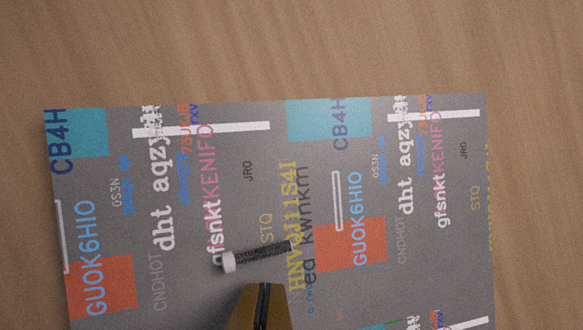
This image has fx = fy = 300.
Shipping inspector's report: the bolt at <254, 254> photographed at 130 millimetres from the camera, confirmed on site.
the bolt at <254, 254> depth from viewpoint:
130 millimetres.
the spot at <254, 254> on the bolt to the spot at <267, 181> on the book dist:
32 millimetres.
